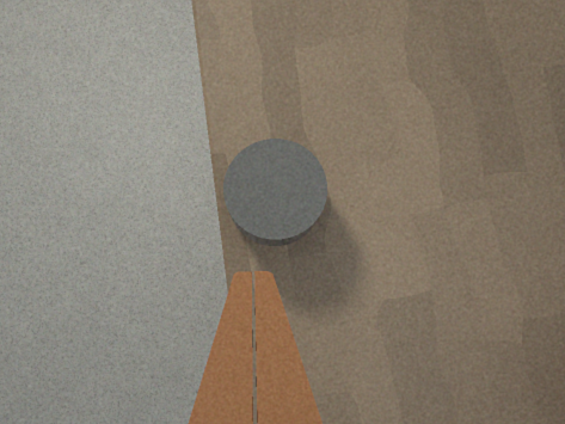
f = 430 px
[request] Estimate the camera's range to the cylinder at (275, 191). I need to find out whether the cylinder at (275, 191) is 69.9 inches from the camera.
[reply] 7 inches.
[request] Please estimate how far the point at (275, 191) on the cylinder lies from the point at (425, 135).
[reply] 3.1 inches.
